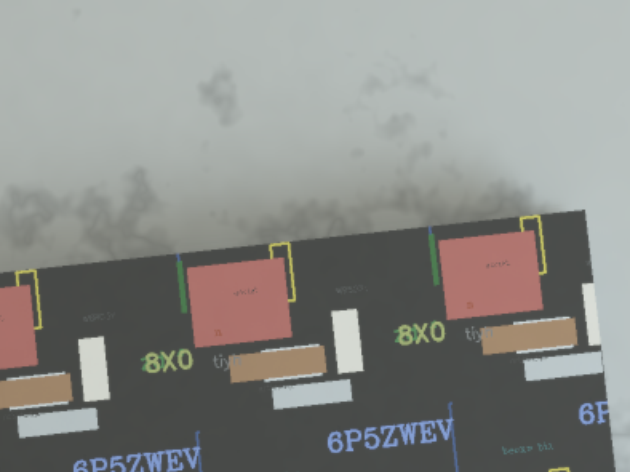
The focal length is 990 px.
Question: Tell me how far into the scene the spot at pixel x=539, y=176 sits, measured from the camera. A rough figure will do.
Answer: 23 cm.

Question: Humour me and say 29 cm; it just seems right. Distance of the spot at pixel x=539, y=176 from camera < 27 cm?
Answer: Yes.

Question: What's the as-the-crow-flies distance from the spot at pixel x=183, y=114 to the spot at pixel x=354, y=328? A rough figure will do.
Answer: 6 cm.

